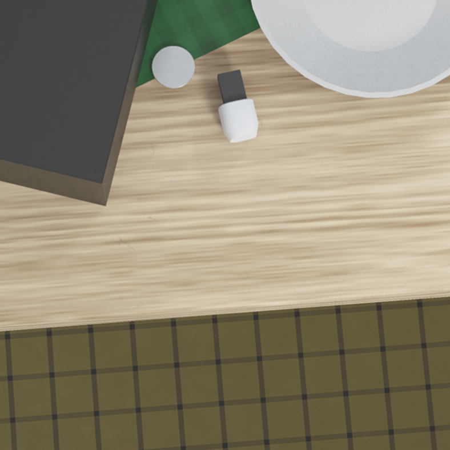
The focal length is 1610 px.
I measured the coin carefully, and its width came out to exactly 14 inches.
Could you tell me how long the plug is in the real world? 1.6 inches
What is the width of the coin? 14 inches can't be right. It looks like about 0.9 inches.
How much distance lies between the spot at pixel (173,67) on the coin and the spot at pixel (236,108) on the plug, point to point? 1.9 inches
